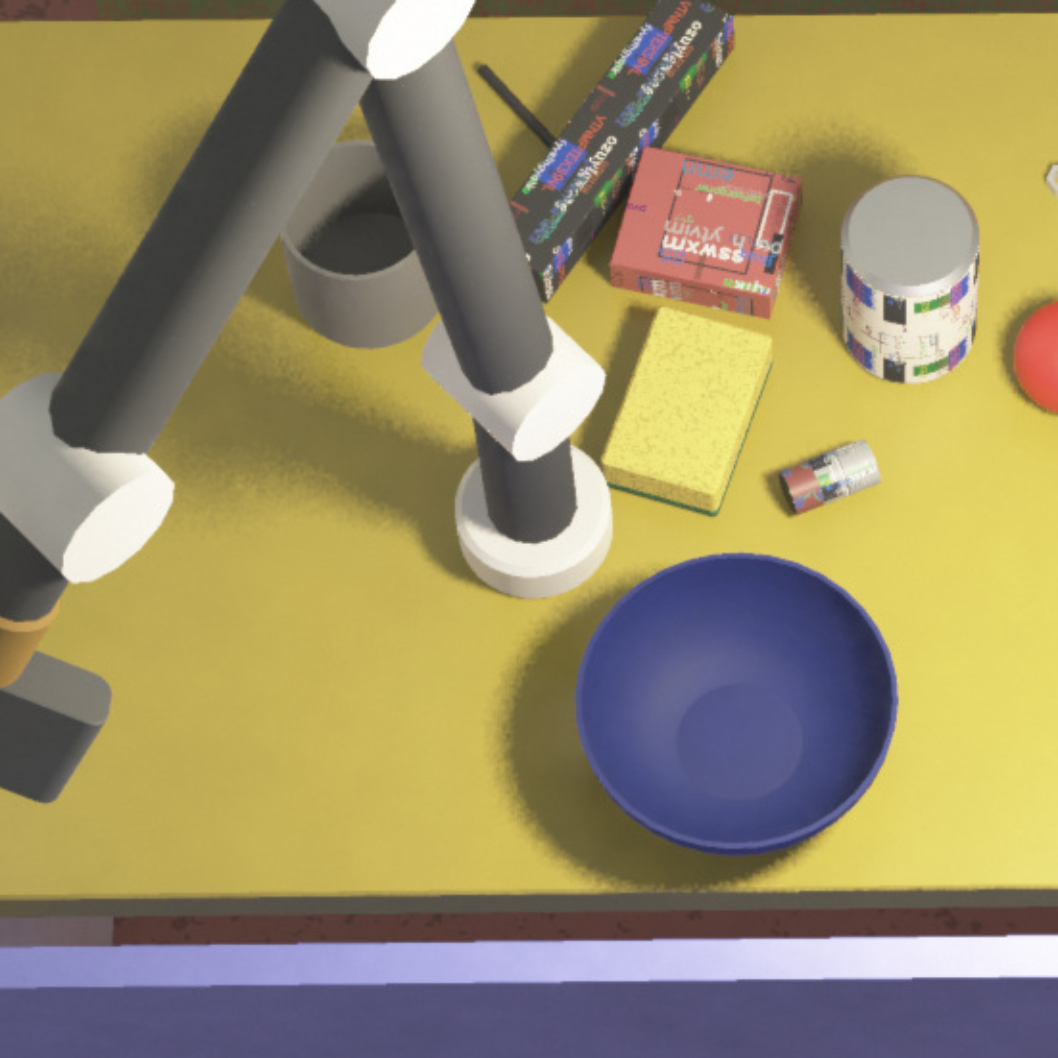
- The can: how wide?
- roughly 7cm
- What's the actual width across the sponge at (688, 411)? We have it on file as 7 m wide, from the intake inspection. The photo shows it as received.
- I think there's been a mix-up: it looks like 7cm, not 7 m.
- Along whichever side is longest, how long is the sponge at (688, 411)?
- roughly 11cm
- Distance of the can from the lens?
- roughly 269cm
